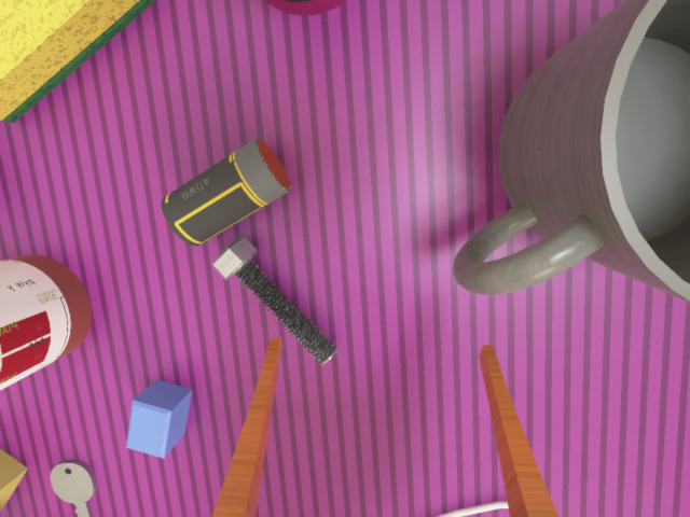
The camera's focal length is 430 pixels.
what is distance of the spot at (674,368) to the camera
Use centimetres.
19.4
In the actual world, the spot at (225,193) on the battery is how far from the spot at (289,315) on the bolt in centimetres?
6.1
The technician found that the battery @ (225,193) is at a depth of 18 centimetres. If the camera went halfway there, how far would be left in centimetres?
9
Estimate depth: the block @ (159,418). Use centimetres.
20.6
